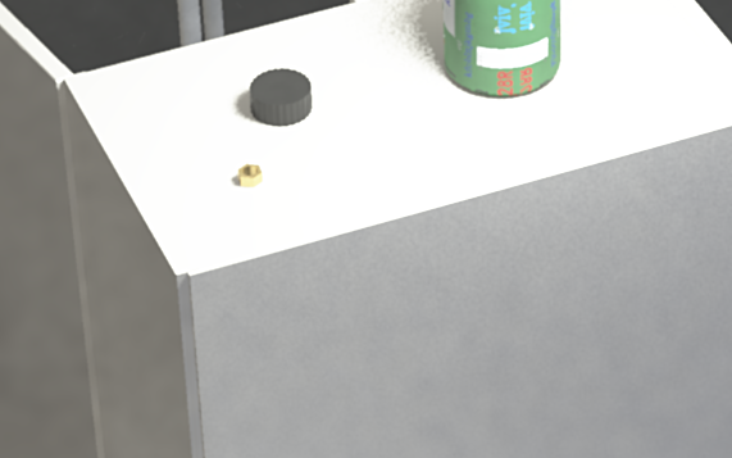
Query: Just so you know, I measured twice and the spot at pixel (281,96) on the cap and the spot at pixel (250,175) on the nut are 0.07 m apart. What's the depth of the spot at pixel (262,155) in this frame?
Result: roughly 2.39 m
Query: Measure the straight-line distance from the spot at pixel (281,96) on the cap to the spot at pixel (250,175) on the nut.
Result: 0.07 m
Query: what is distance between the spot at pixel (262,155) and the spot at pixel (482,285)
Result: roughly 0.18 m
